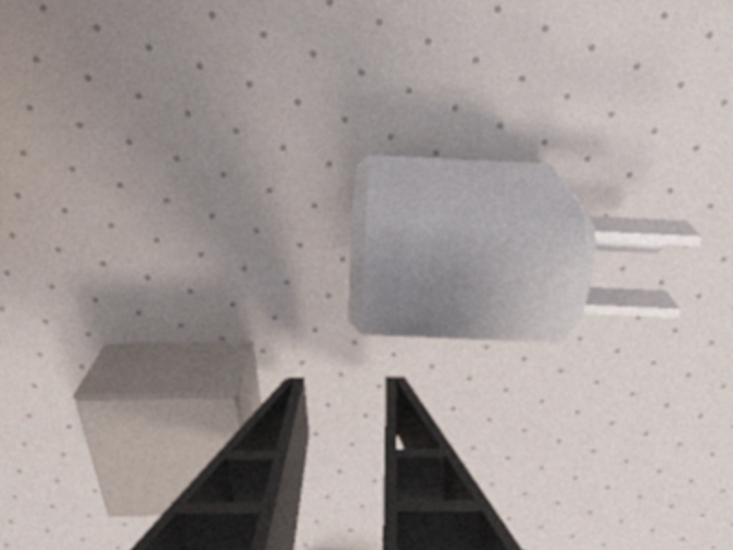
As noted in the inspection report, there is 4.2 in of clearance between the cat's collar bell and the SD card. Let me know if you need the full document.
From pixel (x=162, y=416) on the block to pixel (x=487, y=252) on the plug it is 2.7 in.
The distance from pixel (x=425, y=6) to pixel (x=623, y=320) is 2.9 in.
